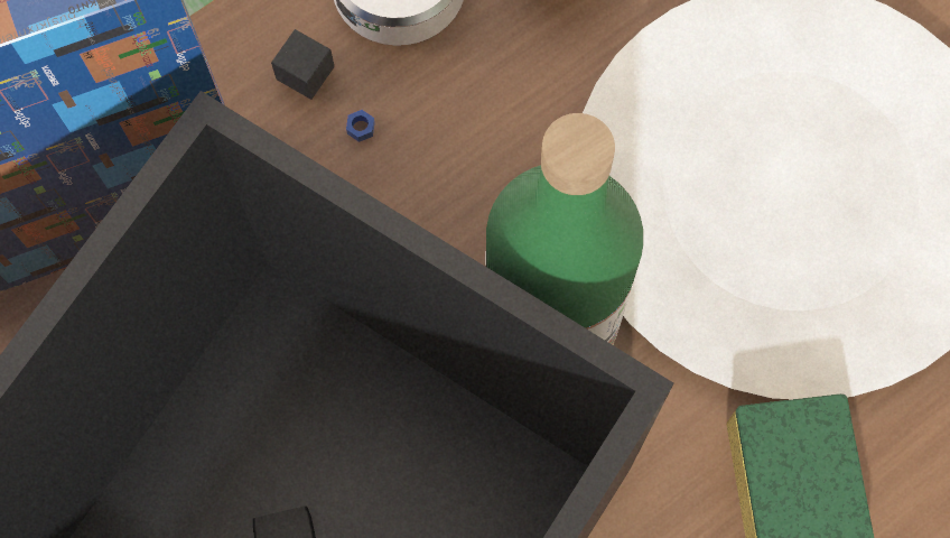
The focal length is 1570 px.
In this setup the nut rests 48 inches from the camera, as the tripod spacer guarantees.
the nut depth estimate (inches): 48
